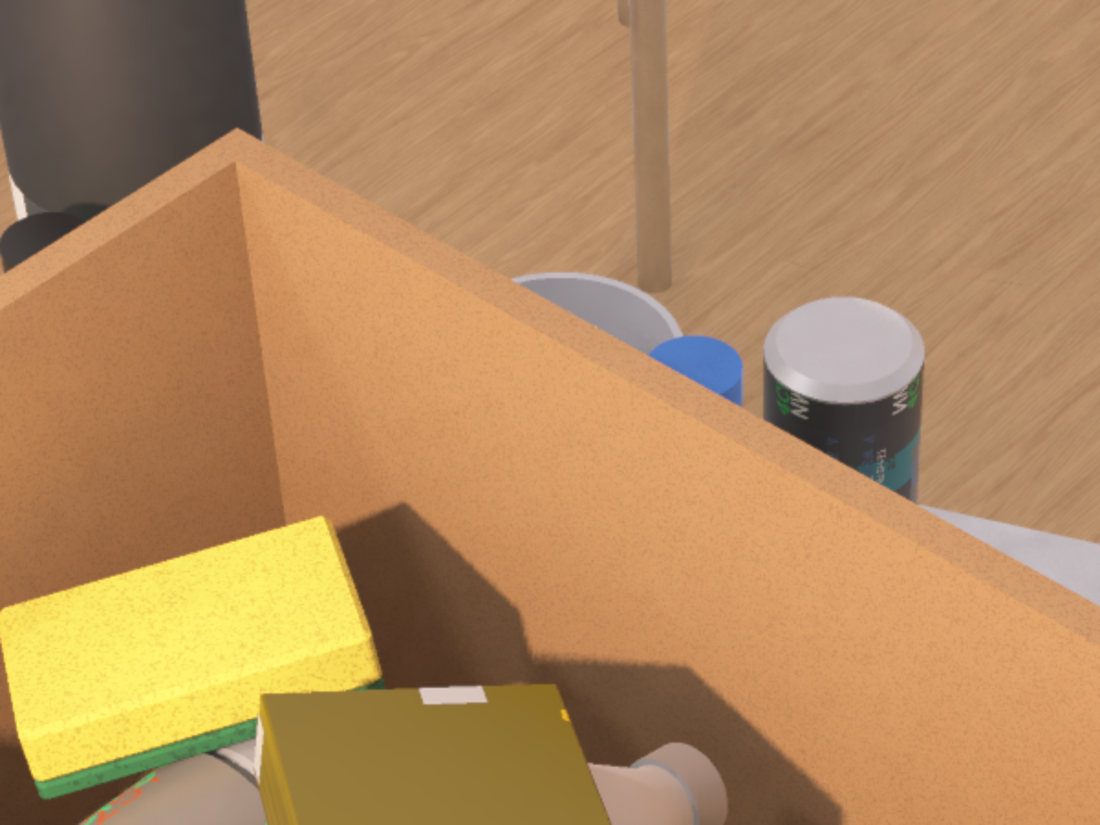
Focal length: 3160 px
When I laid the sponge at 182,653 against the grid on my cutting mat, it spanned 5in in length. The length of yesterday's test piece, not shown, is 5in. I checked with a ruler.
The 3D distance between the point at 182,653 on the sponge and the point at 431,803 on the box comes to 6in.
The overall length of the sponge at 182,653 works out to 5in.
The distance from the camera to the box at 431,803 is 40in.
